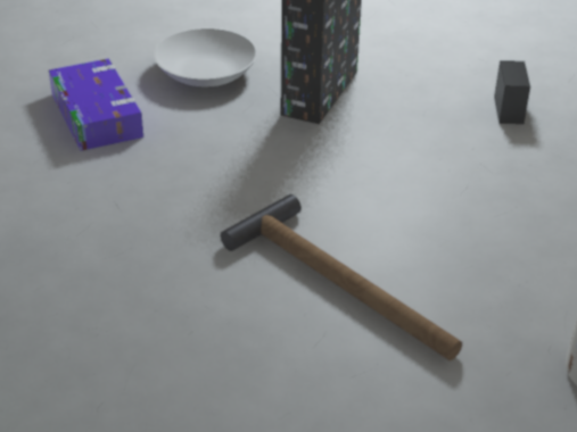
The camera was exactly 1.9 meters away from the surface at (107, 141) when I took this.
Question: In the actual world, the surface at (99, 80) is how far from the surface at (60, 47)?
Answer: 0.25 meters

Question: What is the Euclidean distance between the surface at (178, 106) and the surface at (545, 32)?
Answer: 0.78 meters

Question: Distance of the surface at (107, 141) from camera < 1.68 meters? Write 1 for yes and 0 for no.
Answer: 0

